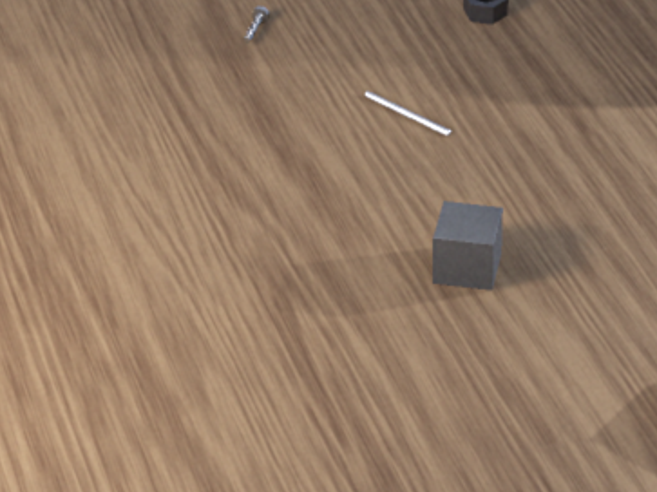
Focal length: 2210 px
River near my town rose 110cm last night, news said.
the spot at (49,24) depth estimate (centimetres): 181
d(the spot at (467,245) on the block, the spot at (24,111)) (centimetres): 40
